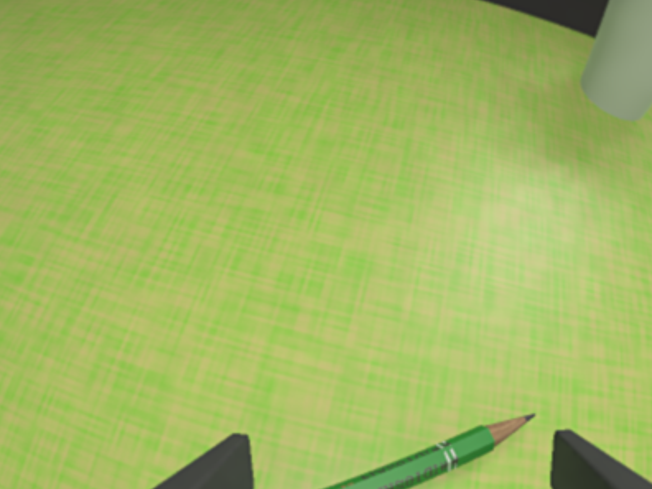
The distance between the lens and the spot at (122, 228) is 18.5 cm.
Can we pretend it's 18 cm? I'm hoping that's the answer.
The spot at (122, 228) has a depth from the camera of 18.5 cm.
